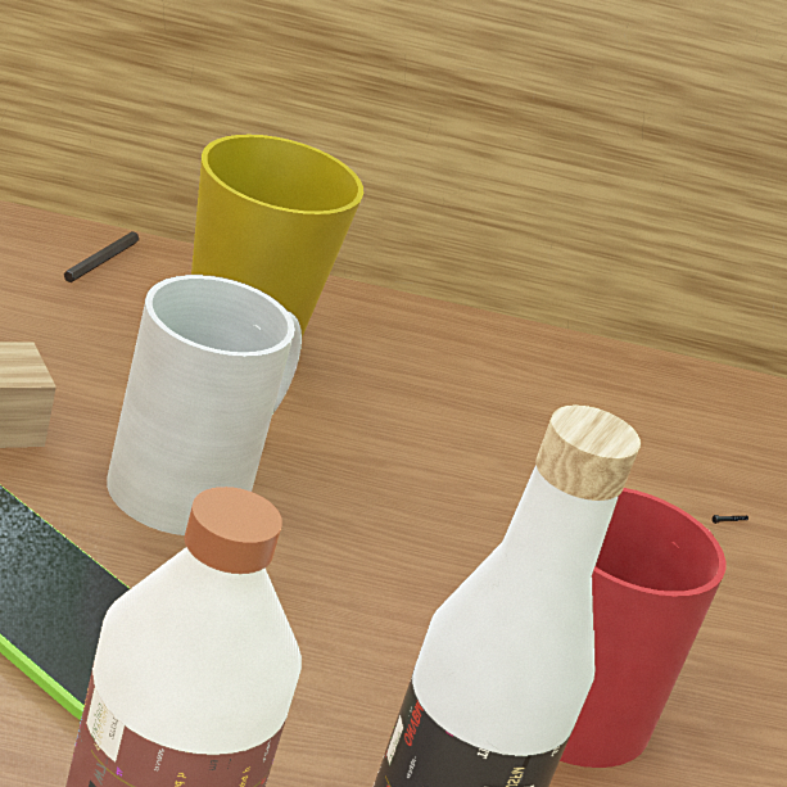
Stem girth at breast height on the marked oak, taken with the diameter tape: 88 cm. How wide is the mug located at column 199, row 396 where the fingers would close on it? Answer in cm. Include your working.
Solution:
Distance from the camera: about 91.4 cm
Endpoints: (126, 390), (270, 421)
Size in the image = sqrt((270 - 126)^2 + (421 - 390)^2) = 147 px
Focal length: about 1960 px
Actual size = distance from the camera * size in the image / focal length = 91.4 * 147 / 1960 = 6.9 cm
